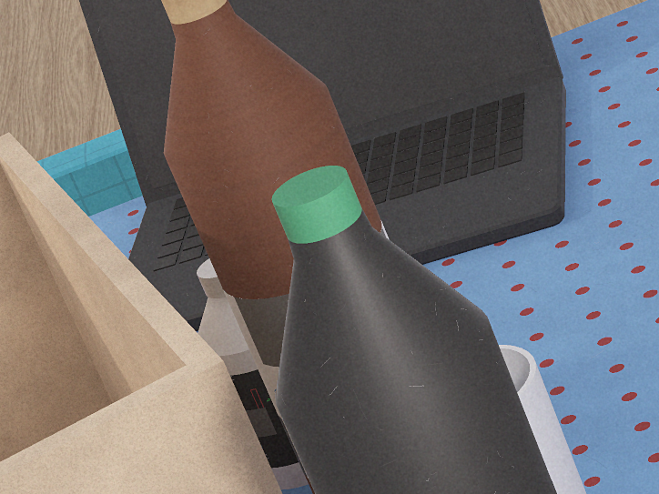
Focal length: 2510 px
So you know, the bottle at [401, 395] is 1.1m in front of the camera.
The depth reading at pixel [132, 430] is 1.238m.
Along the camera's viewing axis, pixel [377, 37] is 2.099m out.
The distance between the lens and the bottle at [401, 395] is 1.1m.
